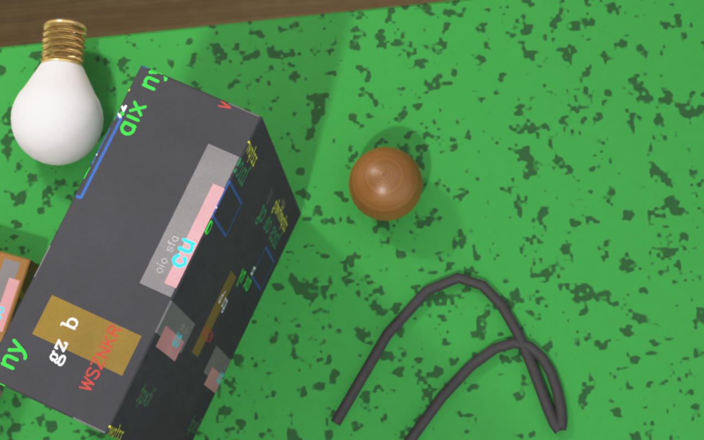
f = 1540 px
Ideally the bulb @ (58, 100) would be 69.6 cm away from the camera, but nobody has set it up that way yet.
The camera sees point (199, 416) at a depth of 87.4 cm.
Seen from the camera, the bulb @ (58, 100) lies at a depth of 88.1 cm.
